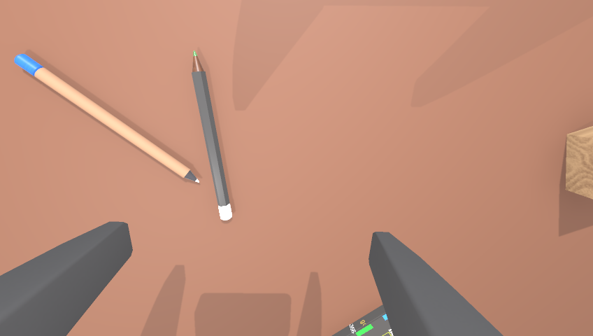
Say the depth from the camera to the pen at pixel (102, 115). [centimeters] approximately 17.5 centimetres
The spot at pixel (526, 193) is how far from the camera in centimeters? approximately 23.7 centimetres
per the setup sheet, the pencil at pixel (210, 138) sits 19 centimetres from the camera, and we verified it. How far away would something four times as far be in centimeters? 76 centimetres
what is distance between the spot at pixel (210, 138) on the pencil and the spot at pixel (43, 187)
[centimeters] approximately 12.7 centimetres
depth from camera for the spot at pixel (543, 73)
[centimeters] approximately 21.2 centimetres
